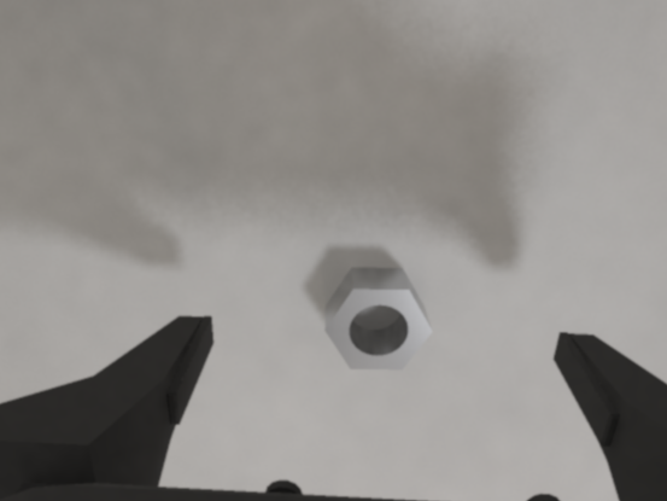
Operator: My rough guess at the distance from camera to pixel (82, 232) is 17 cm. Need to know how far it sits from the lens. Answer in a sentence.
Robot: It's about 15.3 cm away.
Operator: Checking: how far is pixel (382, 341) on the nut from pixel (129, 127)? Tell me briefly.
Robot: Around 9 cm.
